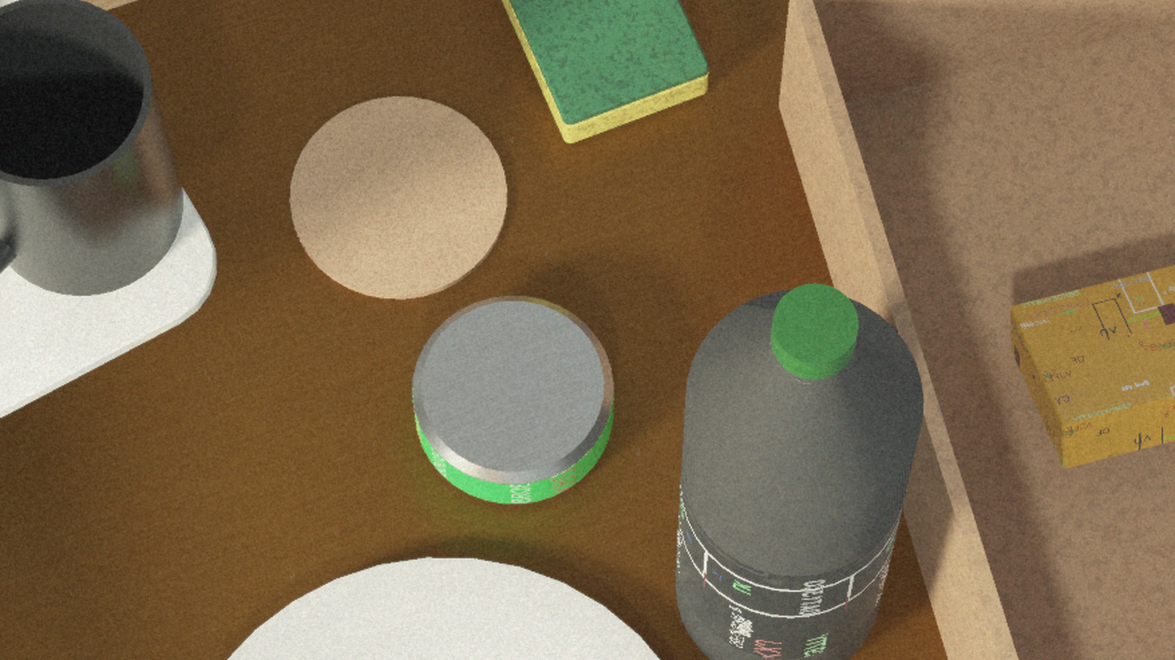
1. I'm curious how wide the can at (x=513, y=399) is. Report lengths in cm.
8 centimeters
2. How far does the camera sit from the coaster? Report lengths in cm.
165 centimeters
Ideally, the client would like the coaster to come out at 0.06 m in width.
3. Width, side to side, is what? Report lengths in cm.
9 centimeters
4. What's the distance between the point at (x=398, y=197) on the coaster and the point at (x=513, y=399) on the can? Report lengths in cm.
12 centimeters
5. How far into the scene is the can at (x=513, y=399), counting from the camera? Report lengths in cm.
159 centimeters
